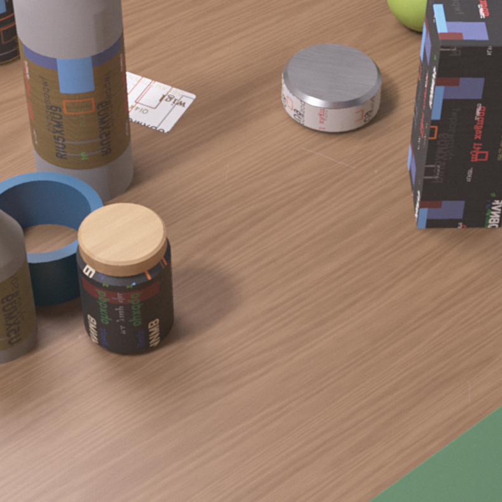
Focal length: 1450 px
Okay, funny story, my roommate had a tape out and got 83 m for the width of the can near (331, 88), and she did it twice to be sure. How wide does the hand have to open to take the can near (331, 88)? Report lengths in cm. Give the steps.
83 m can't be right, so I'll go by the picture.
Distance from the camera ~ 123.4 cm
Endpoints: (282, 86), (380, 89)
Apparent size = sqrt((380 - 282)**2 + (89 - 86)**2) = 98 px
Physical size = distance from the camera * apparent size / focal length = 123.4 * 98 / 1450 = 8.3 cm
